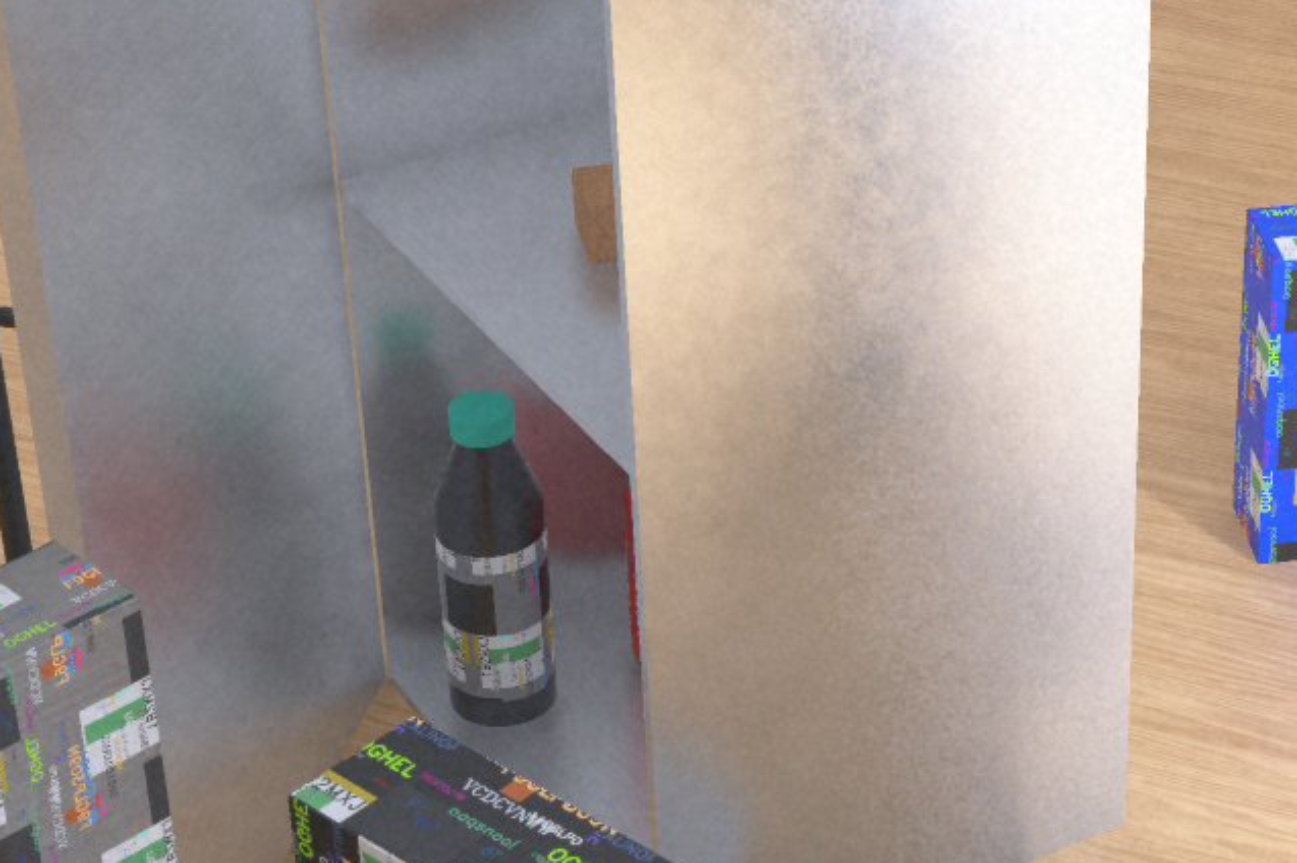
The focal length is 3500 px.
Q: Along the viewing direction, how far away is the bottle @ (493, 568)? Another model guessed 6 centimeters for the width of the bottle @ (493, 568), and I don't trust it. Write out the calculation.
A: Actual size ~ 5.0 cm
Edge pixels: (439, 563), (547, 553)
Size in pixels = sqrt((547 - 439)**2 + (563 - 553)**2) = 108 px
Depth = focal length * actual size / size in pixels = 3500 * 5.0 / 108 = 162.0 cm
